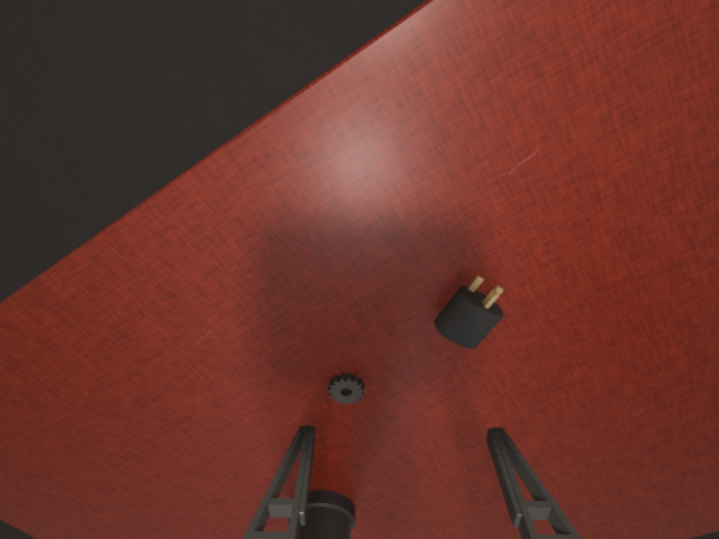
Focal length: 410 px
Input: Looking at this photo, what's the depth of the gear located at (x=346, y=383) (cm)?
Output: 42.9
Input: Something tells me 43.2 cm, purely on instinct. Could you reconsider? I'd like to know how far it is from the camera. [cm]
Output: 42.9
